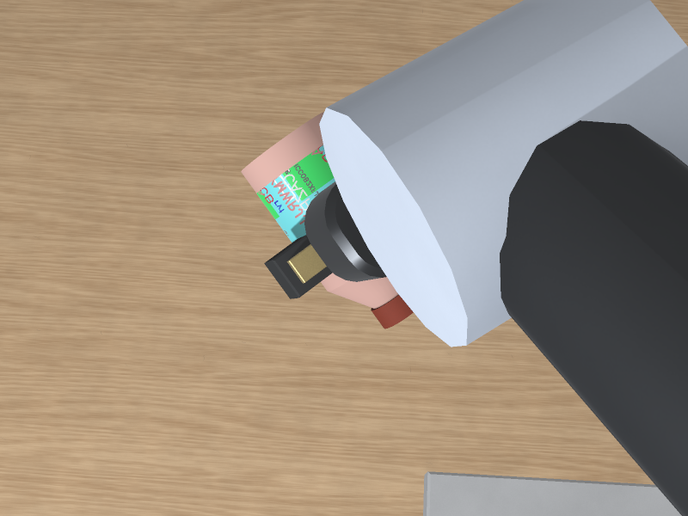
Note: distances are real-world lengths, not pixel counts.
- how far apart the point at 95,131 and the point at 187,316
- 37.2 centimeters
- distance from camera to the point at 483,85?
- 27.3 centimeters
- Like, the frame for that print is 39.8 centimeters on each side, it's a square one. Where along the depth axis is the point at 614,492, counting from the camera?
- 67.9 centimeters
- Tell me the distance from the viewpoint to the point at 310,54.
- 167.7 centimeters
